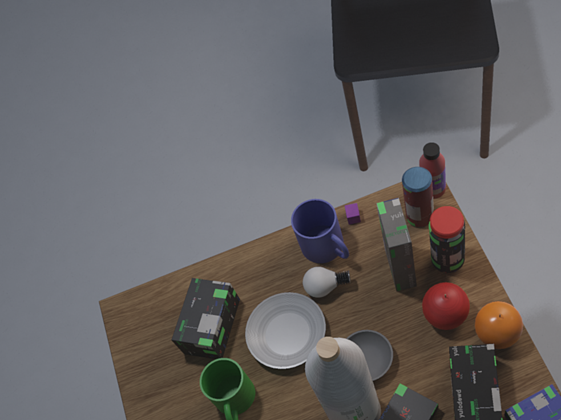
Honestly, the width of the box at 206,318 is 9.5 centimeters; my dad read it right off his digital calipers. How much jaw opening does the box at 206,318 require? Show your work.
Physical span = 9.5 cm, as given
No estimate is needed, so the answer is 9.5 cm.
